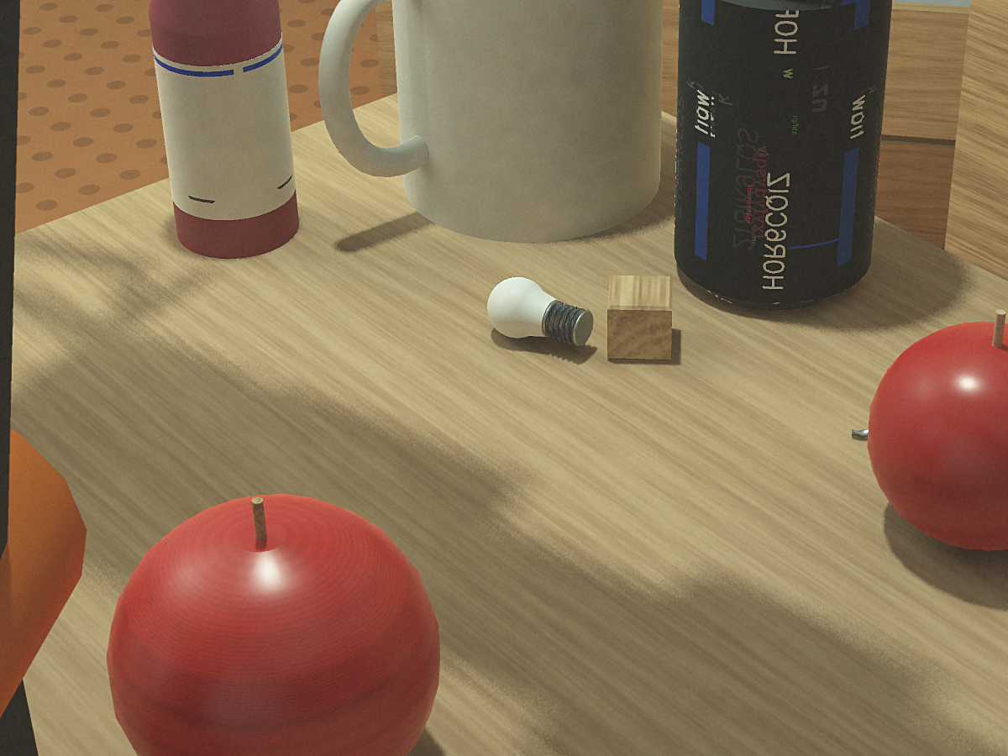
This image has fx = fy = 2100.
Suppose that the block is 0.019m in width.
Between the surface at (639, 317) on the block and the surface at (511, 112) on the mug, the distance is 0.088m.
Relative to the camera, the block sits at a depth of 0.628m.
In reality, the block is 0.019m wide.
